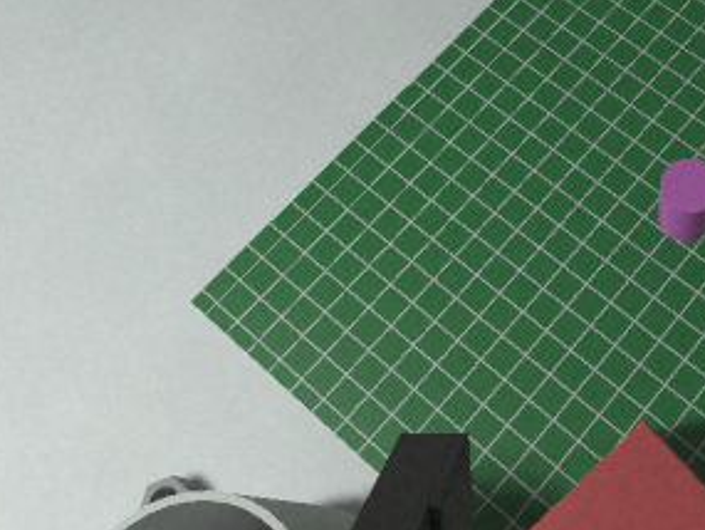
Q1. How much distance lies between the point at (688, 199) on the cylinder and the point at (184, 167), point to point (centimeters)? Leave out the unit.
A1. 25.9

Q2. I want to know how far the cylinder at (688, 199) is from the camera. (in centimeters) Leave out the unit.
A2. 33.3

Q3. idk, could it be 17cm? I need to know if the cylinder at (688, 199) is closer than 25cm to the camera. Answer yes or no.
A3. no

